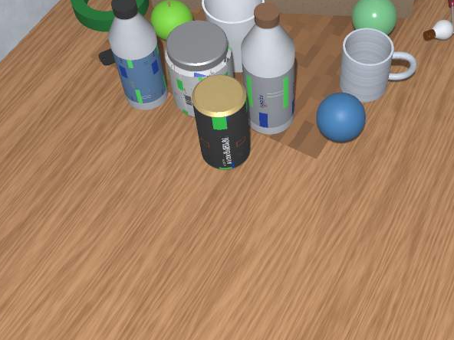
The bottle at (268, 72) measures 0.064 m across.
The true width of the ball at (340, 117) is 0.065 m.
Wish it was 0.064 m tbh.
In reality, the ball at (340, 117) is 0.065 m wide.
